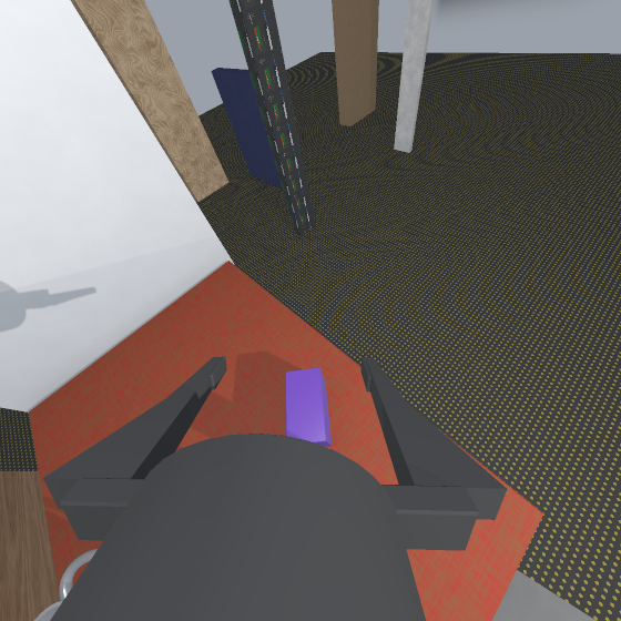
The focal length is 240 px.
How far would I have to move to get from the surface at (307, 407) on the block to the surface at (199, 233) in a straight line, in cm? 45.9
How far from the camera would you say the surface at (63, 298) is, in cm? 44.9
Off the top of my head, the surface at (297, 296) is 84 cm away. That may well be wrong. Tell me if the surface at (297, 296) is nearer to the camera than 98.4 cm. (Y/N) N
